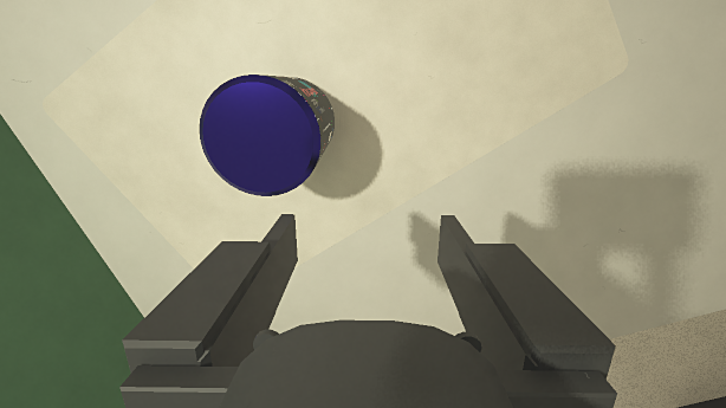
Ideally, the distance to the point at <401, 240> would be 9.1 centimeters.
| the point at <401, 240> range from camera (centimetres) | 34.4 |
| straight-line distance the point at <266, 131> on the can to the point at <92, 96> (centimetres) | 21.5 |
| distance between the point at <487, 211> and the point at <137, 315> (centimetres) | 70.9 |
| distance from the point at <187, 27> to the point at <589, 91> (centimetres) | 35.1 |
